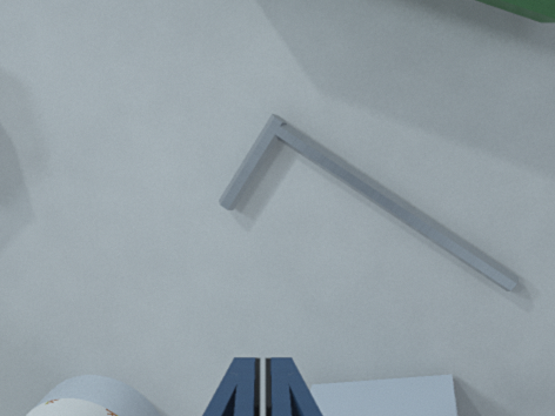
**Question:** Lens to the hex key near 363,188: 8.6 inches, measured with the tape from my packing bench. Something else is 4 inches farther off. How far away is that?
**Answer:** 12.6 inches

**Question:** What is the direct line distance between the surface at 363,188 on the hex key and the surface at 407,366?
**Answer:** approximately 2.6 inches

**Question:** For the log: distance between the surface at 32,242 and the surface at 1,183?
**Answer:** approximately 1 inch

